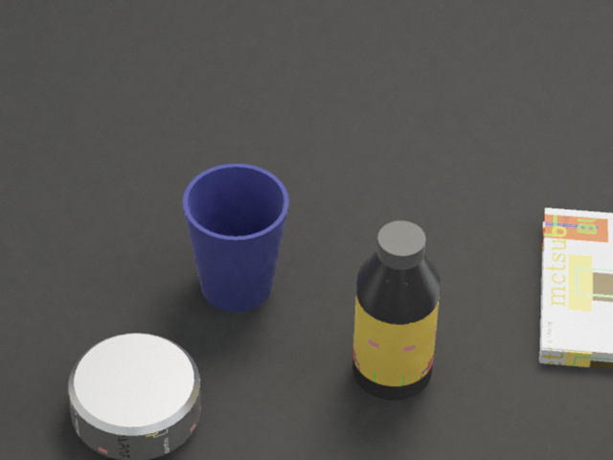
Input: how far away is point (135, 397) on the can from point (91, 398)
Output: 0.03 m
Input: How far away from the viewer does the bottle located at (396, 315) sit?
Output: 1.35 m
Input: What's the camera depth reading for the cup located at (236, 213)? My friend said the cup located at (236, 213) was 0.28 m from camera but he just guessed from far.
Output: 1.46 m
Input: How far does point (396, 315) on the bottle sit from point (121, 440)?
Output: 0.19 m
